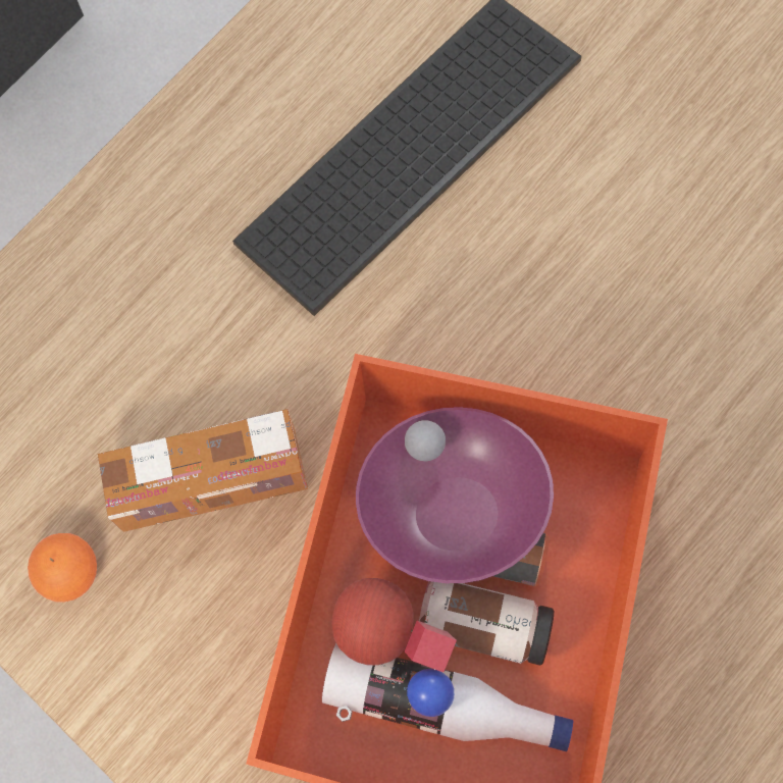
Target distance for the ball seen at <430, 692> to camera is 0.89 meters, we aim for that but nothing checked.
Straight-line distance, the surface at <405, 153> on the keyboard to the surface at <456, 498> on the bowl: 0.416 meters.
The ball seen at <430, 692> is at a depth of 1.106 meters.
